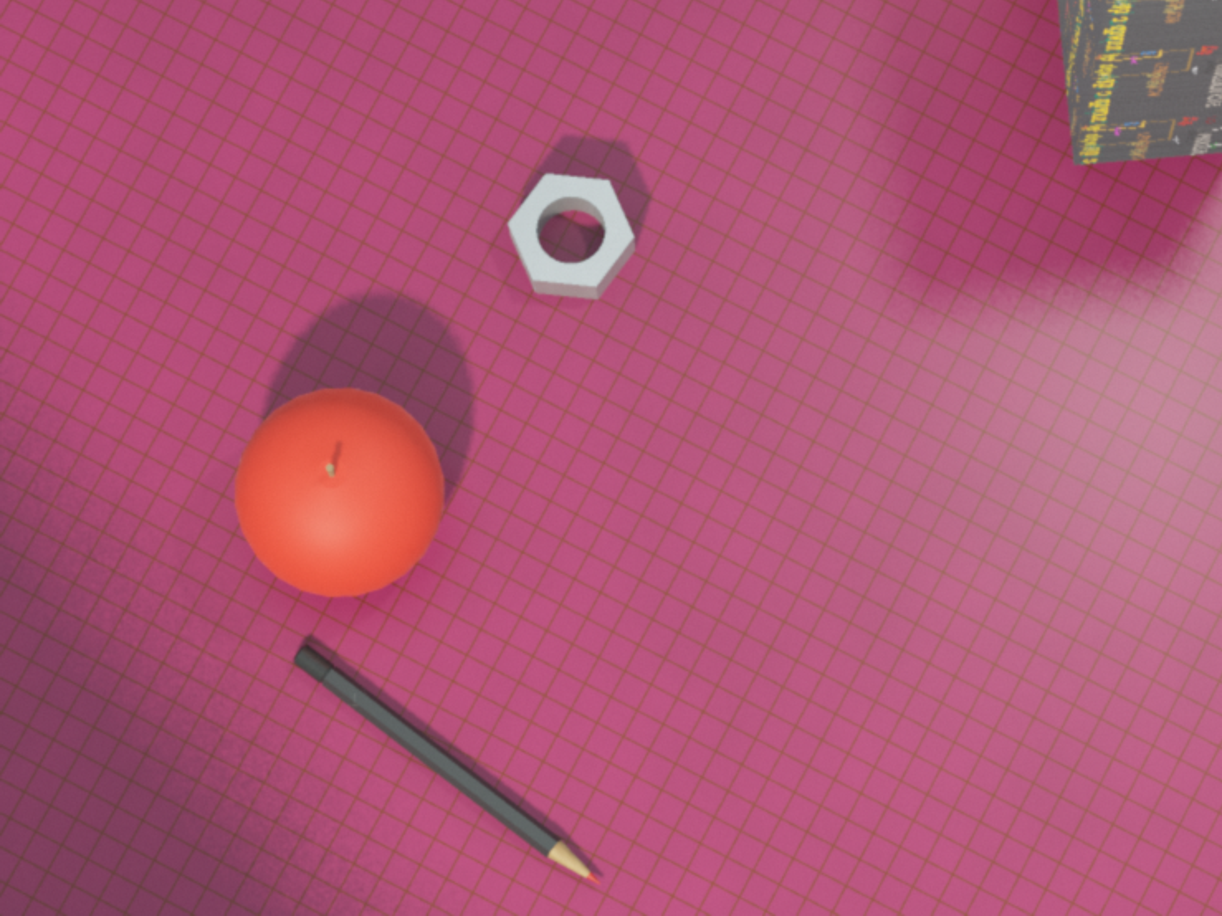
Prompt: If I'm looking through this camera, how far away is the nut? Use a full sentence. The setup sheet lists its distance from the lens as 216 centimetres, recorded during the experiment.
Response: In camera coordinates, the nut has a depth of 216 centimetres.

